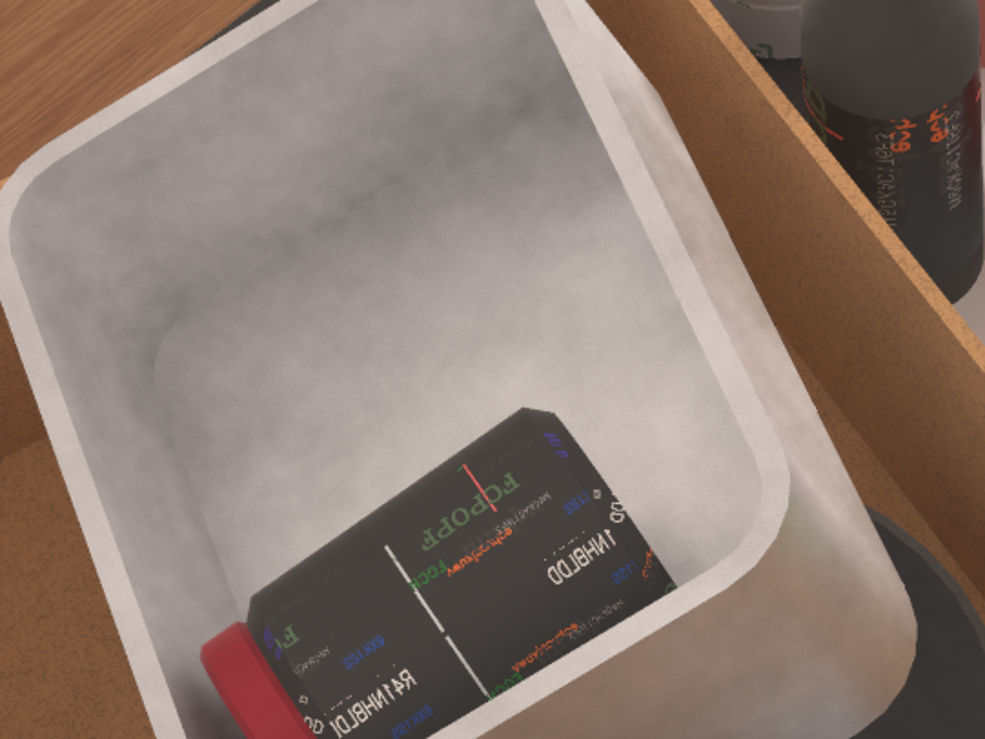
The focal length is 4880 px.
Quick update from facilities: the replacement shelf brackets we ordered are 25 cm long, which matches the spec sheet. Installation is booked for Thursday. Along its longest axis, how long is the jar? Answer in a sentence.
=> The true length of the jar, not its pixel size, is 11 cm.
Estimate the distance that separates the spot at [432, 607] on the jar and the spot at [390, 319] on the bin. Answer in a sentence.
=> Between the spot at [432, 607] on the jar and the spot at [390, 319] on the bin, the distance is 18 cm.
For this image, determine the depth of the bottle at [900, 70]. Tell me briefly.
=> The bottle at [900, 70] sits 144 cm from the camera.
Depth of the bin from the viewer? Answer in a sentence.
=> Relative to the camera, the bin sits at a depth of 143 cm.
